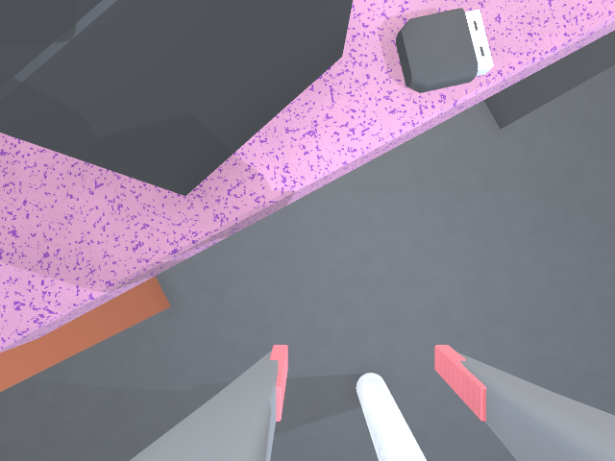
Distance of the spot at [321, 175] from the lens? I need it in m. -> I'd say 0.124 metres.
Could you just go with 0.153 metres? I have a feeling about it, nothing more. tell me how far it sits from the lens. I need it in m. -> That's 0.124 metres.
